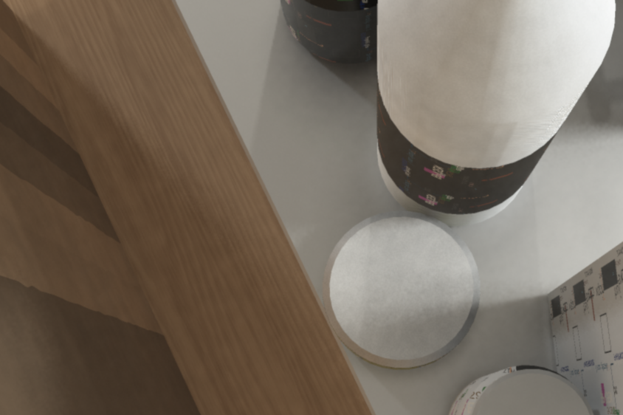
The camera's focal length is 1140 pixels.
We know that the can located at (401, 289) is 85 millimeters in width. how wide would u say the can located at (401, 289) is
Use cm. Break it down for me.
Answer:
Physical size = 8.5 cm (given)
There's nothing to calculate: the width is 8.5 cm.
